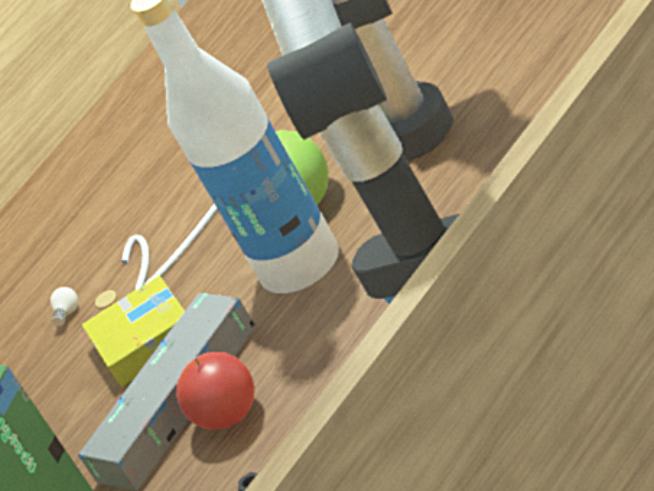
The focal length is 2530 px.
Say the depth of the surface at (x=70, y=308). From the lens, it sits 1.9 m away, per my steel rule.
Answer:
1.9 m
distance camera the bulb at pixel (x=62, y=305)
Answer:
1.9 m
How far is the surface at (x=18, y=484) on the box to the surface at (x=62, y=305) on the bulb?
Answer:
0.29 m
